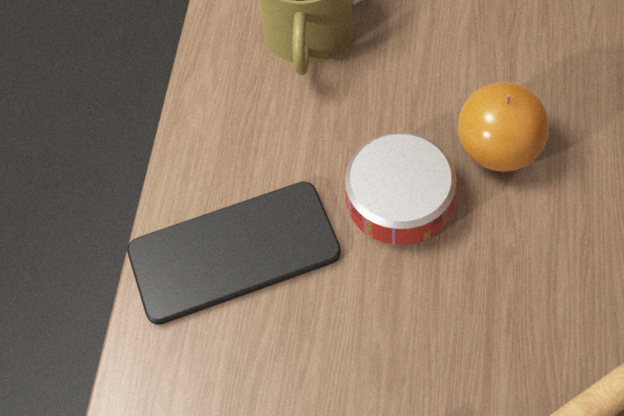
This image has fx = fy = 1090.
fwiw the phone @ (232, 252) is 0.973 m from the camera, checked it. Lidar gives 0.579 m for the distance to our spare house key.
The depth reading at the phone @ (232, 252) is 0.973 m.
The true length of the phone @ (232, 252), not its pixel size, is 0.178 m.
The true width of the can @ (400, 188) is 0.097 m.
